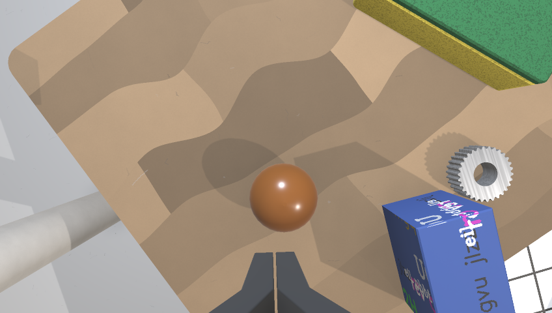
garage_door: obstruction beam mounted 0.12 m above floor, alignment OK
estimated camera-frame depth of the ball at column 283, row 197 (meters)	0.19
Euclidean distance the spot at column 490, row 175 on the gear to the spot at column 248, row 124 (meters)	0.15
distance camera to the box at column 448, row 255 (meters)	0.18
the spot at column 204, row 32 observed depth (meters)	0.22
